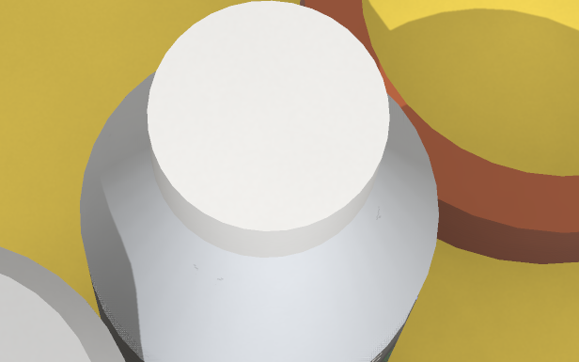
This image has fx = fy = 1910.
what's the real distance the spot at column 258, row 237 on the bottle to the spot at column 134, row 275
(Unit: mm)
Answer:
34 mm
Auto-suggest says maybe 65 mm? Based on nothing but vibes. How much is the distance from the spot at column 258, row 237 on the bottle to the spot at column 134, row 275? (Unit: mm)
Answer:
34 mm
